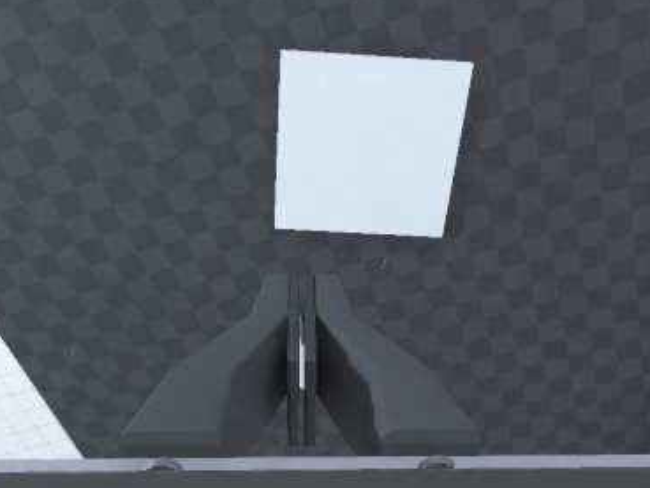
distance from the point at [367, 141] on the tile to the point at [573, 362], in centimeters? approximately 17.3 cm
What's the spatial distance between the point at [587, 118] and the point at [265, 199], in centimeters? approximately 15 cm
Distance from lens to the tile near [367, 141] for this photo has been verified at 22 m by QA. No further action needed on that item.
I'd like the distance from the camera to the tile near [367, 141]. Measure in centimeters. That 22 m doesn't fit this picture. I'd estimate 21.8 cm.
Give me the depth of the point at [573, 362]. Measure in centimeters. approximately 28.3 cm
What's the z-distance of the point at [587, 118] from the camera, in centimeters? approximately 22.3 cm
